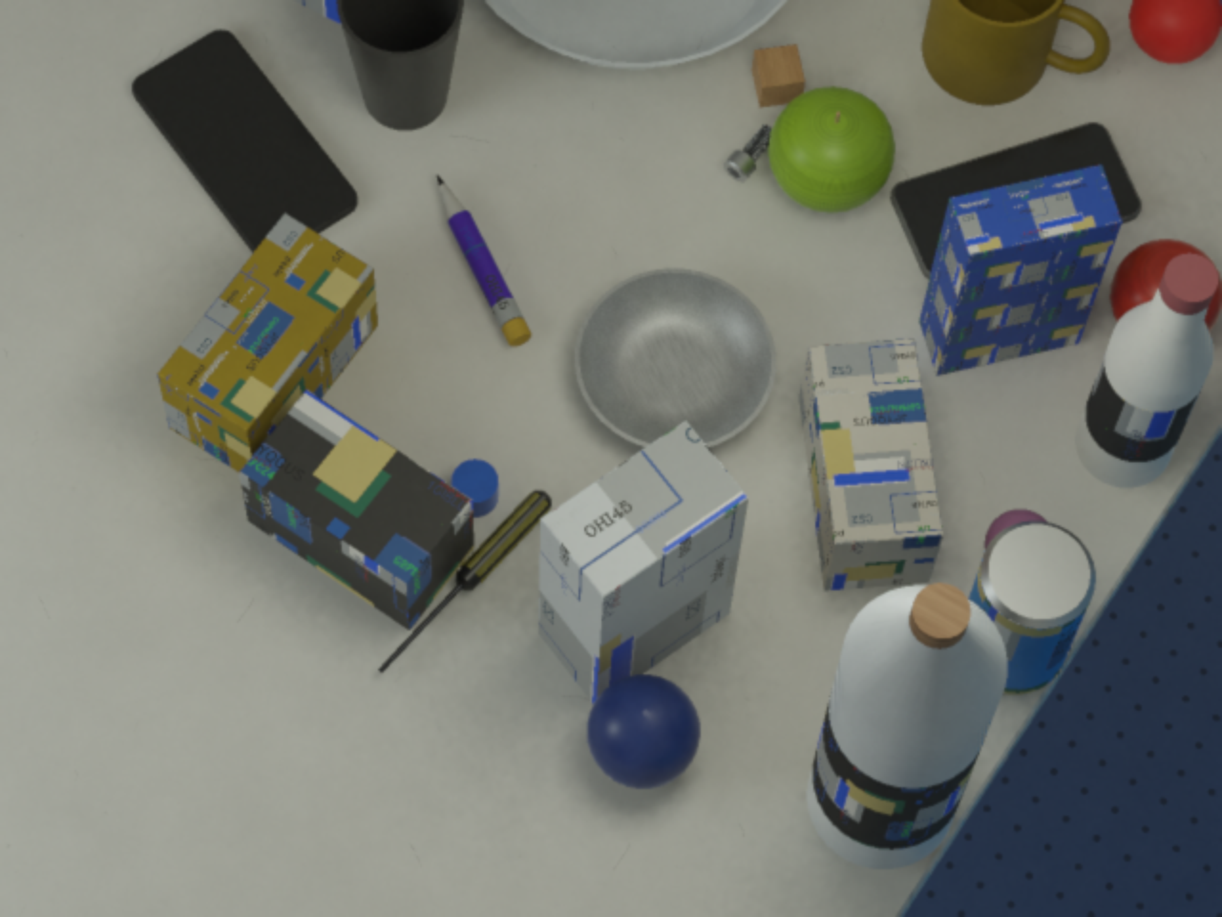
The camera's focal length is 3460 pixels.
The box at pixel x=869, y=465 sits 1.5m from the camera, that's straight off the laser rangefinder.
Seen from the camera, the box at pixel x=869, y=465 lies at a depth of 1.5m.
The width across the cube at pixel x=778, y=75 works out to 0.02m.
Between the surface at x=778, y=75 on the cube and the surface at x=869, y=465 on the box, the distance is 0.22m.
